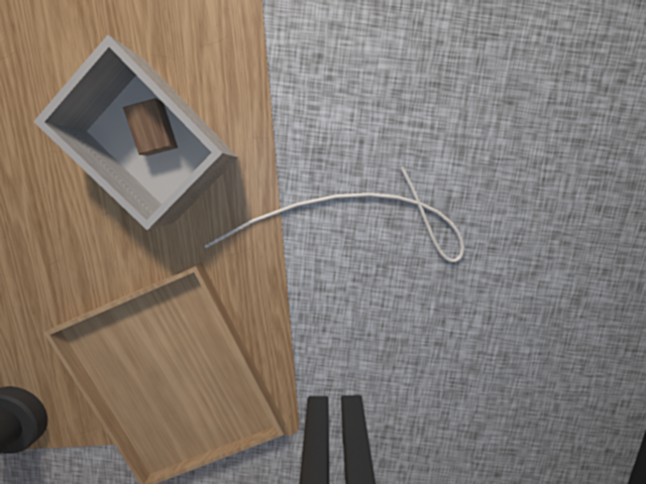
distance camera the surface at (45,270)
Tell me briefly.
Roughly 0.411 m.
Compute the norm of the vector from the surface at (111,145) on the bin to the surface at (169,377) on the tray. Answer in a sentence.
They're about 0.301 m apart.
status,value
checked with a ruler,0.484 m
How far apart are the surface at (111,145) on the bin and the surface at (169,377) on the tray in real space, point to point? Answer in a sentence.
No need to estimate: it's 0.484 m.
